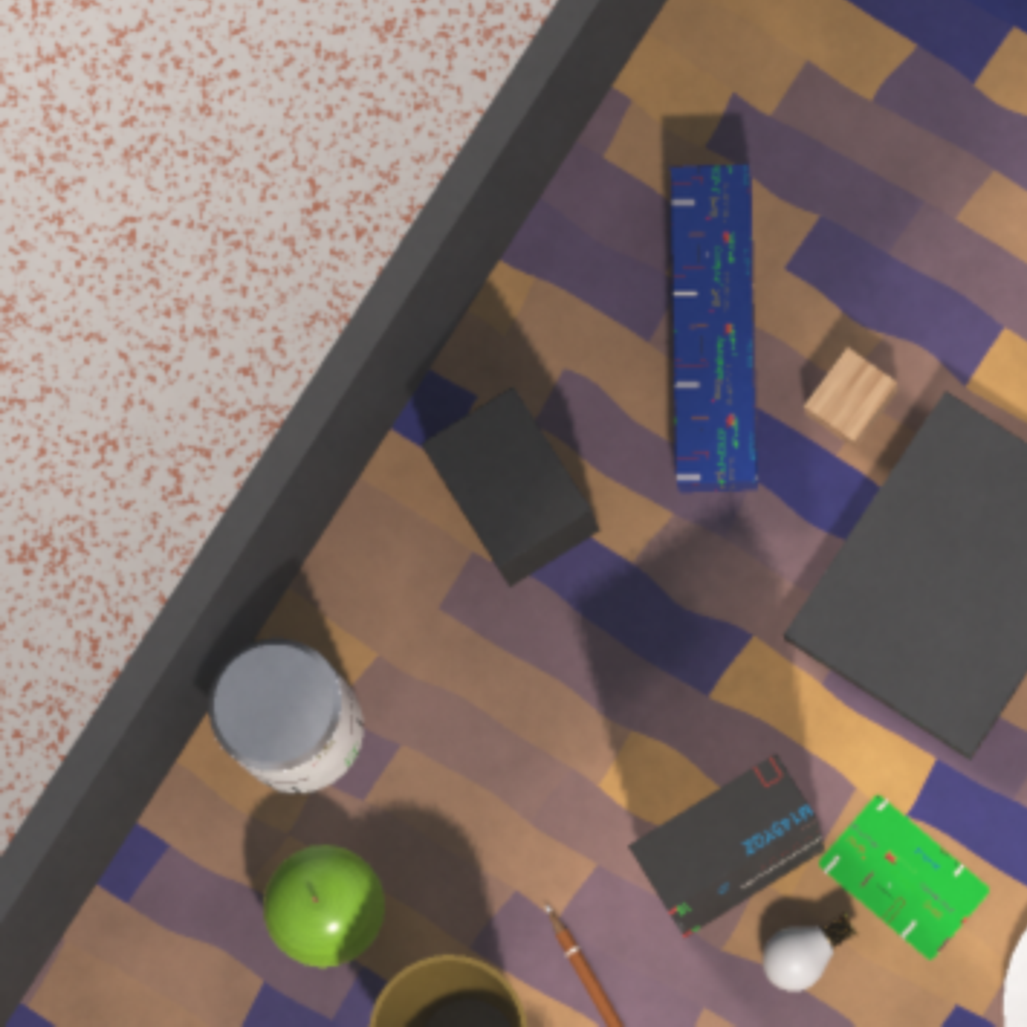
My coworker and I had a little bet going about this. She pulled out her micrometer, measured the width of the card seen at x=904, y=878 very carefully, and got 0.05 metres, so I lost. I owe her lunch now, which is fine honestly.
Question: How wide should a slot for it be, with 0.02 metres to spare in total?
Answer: 0.07 metres.

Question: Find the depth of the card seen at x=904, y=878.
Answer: 2.73 metres.

